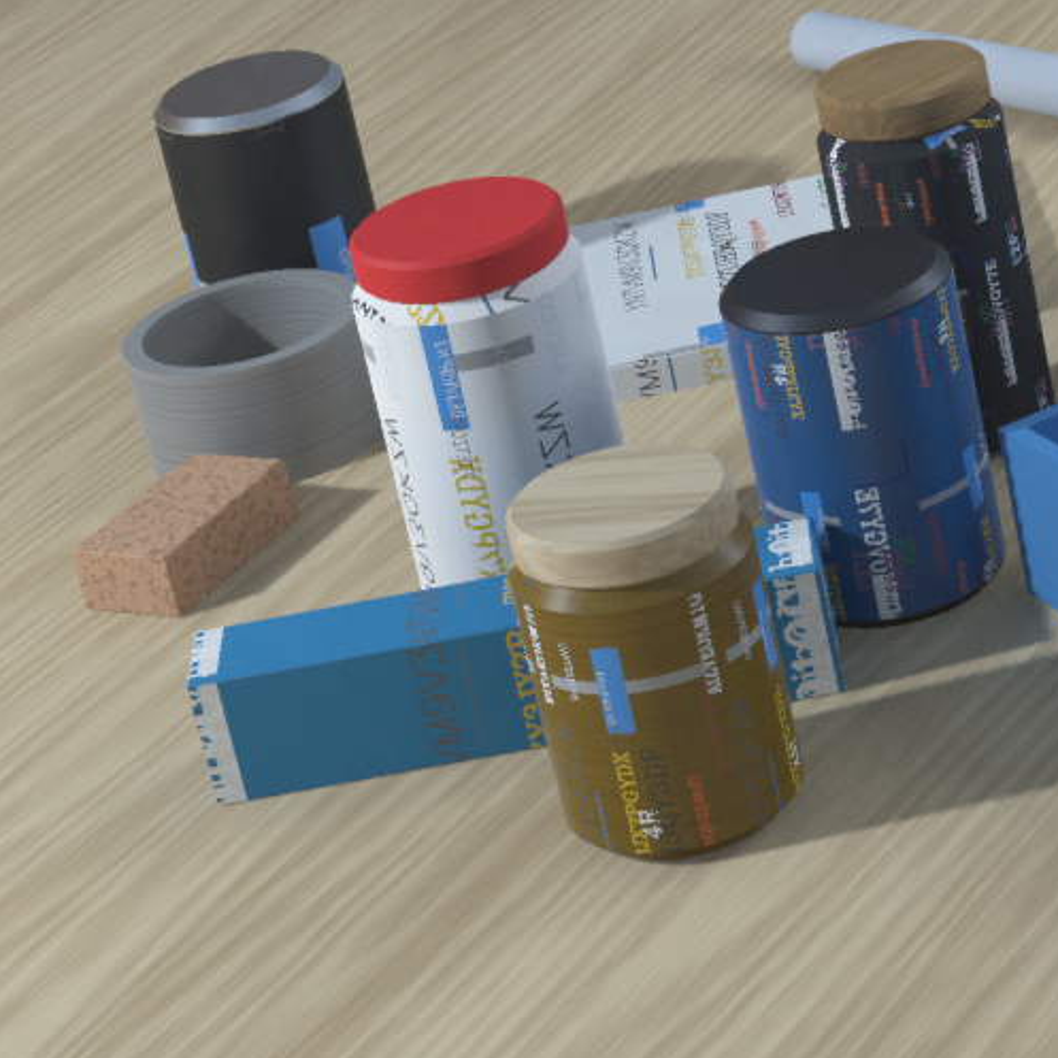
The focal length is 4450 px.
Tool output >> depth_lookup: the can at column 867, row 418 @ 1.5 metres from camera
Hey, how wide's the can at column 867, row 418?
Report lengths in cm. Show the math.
Distance from the camera ≈ 150.0 cm (your figure)
Opposite edges: (750, 450), (977, 405)
Size in the image = √((977 - 750)² + (450 - 405)²) = 231 px
Physical size = distance from the camera · size in the image / focal length = 150.0 · 231 / 4450 = 7.8 cm
